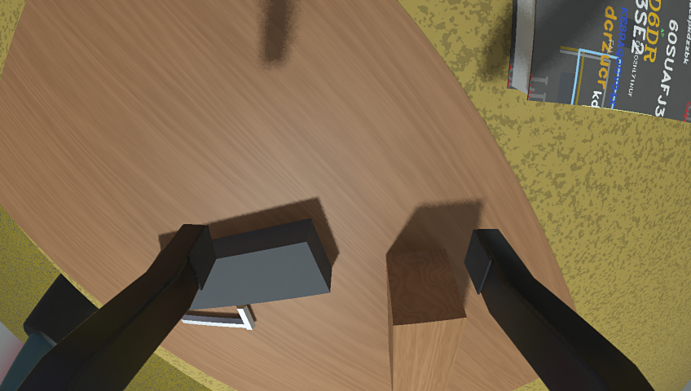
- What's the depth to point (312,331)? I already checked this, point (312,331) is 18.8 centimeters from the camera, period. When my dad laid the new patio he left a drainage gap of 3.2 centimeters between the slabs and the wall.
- The depth of point (312,331) is 18.8 centimeters.
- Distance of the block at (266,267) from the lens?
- The depth of the block at (266,267) is 13.8 centimeters.
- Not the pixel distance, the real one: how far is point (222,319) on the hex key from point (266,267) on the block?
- Between point (222,319) on the hex key and point (266,267) on the block, the distance is 7.3 centimeters.
